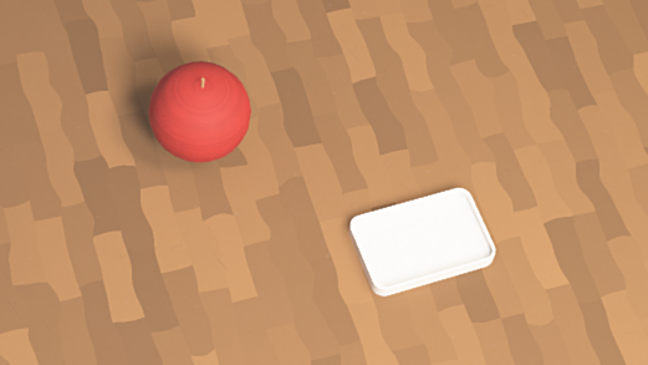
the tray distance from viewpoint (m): 1.6
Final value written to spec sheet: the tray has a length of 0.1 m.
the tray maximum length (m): 0.1
